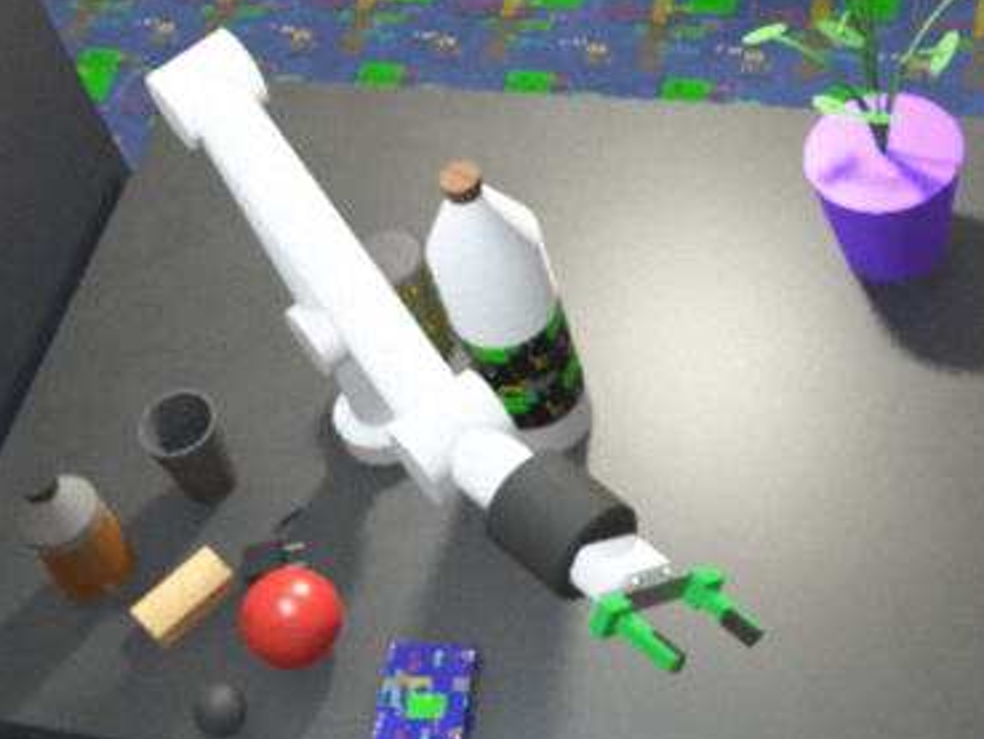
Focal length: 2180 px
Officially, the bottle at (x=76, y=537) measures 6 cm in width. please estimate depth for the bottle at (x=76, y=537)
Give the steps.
Real span = 6.0 cm (from the question)
Endpoints: (40, 556), (107, 512)
Span in pixels = sqrt((107 - 40)^2 + (556 - 512)^2) = 80 px
Depth = focal length * real span / span in pixels = 2180 * 6.0 / 80 = 163.5 cm
